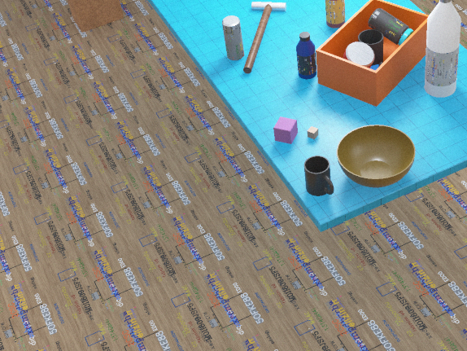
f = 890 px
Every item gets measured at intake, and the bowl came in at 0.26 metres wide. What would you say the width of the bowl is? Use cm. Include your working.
Physical span = 26.0 cm, as given
There's nothing to calculate: the width is 26.0 cm.
